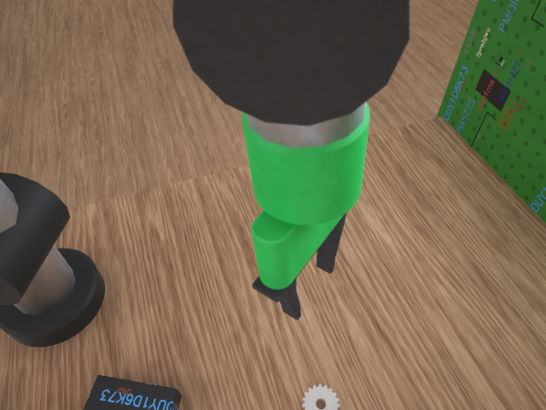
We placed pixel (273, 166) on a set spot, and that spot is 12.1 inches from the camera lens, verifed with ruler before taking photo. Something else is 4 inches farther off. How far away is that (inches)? 16.1 inches.
